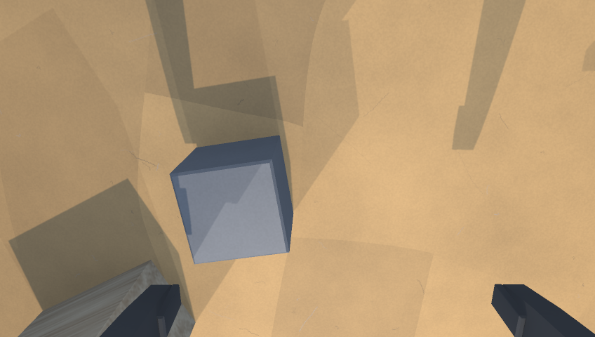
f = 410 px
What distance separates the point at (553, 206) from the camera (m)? Measured from the camera, the point at (553, 206) is 0.156 metres away.
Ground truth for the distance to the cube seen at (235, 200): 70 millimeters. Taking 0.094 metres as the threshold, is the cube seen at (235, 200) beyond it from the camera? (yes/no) no
